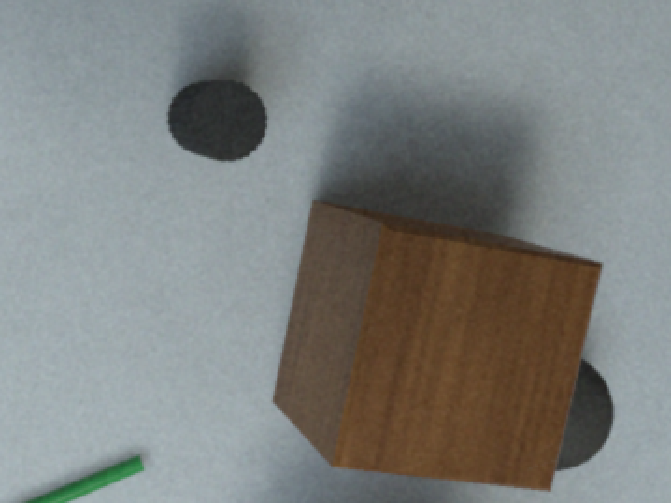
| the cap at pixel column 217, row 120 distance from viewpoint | 220 mm |
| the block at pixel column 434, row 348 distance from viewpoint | 218 mm |
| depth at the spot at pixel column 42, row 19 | 233 mm |
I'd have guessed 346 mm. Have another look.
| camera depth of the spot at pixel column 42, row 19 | 233 mm |
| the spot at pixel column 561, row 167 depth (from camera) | 278 mm |
